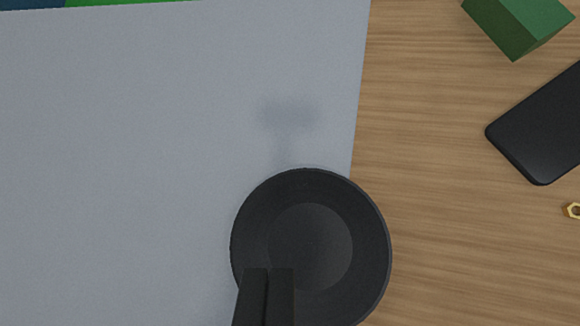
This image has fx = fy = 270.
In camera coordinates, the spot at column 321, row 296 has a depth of 26 centimetres.
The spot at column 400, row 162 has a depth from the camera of 27.1 centimetres.
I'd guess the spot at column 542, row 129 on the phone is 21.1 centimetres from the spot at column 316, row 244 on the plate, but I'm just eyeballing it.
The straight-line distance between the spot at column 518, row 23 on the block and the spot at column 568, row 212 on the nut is 16.9 centimetres.
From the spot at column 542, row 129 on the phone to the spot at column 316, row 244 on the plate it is 23 centimetres.
